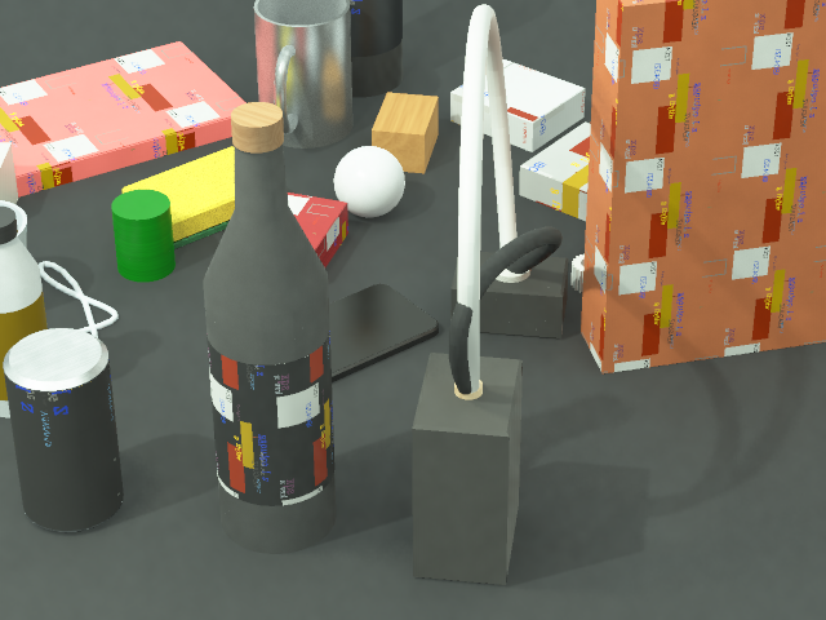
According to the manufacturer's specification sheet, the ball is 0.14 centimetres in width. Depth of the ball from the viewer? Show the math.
0.14 centimetres can't be right, so I'll go by the picture.
True size ≈ 5.5 cm
Edge pixels: (334, 182), (404, 182)
Size in pixels = 404 - 334 = 70 px
Focal length ≈ 2110 px
Distance from the camera = focal length · true size / size in pixels = 2110 · 5.5 / 70 = 165.8 cm
